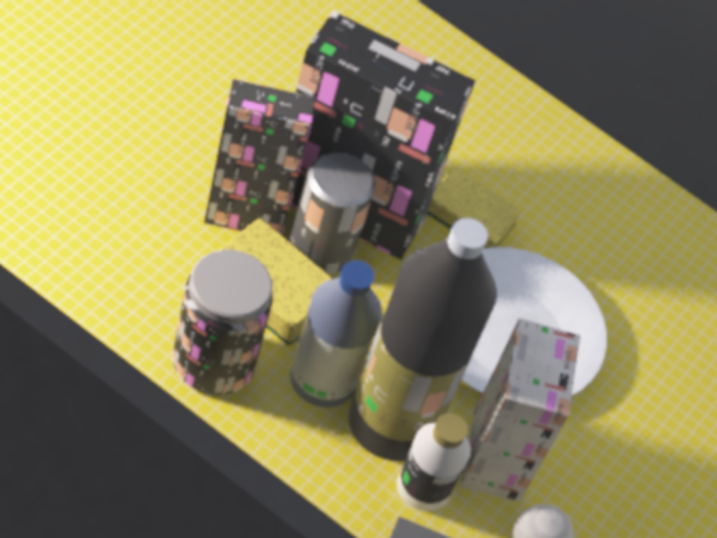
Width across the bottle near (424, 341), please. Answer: Approximately 0.08 metres
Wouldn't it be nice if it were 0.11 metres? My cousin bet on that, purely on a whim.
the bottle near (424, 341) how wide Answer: Approximately 0.08 metres
